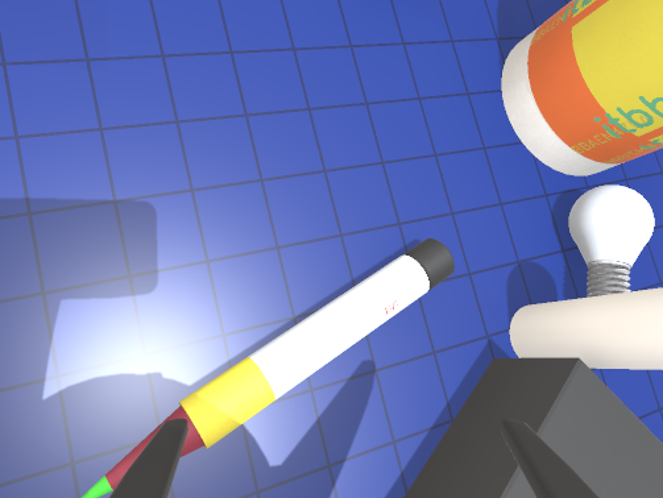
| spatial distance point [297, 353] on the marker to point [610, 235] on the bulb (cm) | 11.9 |
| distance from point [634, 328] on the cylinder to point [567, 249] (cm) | 6.7 |
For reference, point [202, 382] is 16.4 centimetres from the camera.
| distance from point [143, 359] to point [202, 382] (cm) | 1.9 |
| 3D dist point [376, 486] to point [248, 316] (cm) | 6.9 |
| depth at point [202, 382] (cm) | 16.4 |
